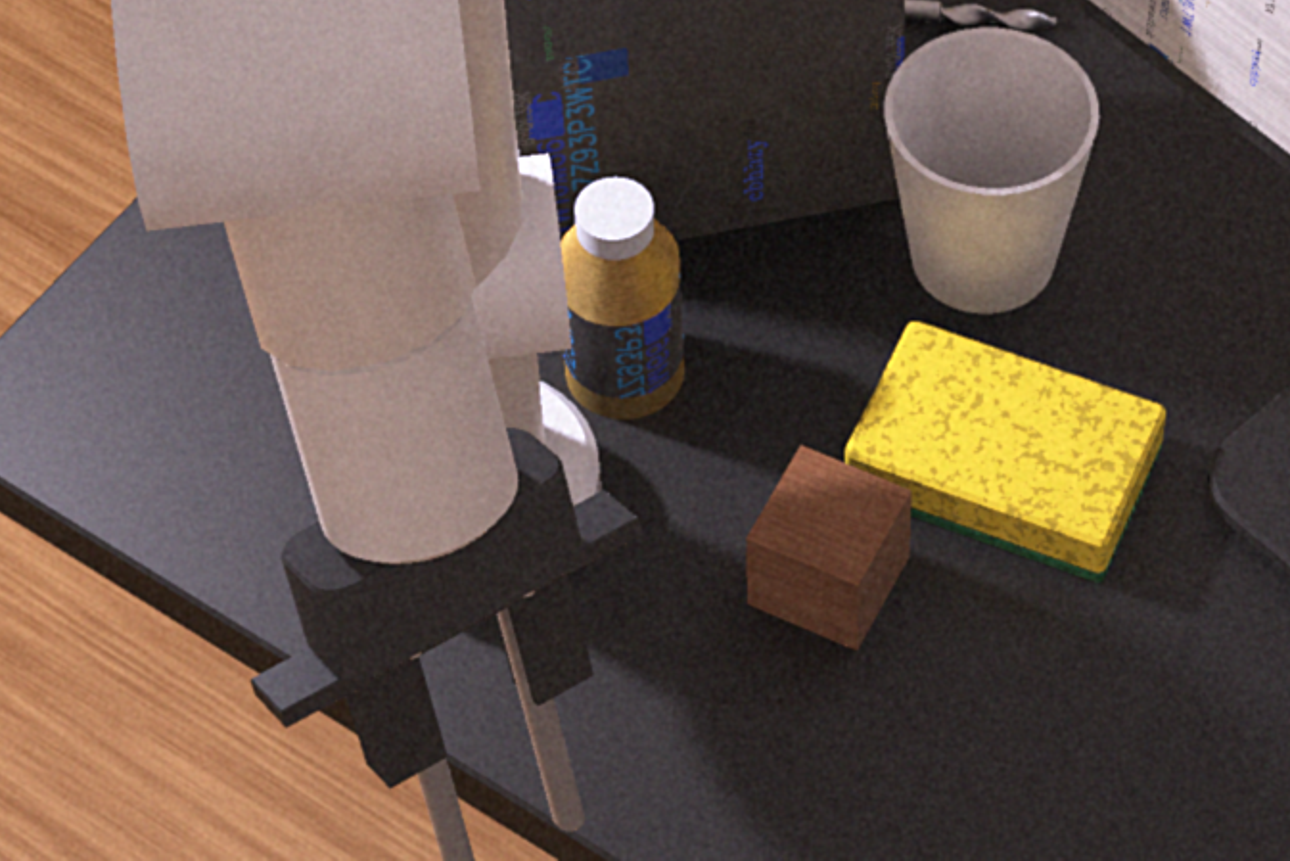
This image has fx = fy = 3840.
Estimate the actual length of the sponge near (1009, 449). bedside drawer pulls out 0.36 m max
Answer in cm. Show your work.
Depth ≈ 150.4 cm
Opposite edges: (871, 401), (1140, 498)
Size in the image = √((1140 - 871)² + (498 - 401)²) = 286 px
Actual size = depth × size in the image / focal length = 150.4 × 286 / 3840 = 11.2 cm
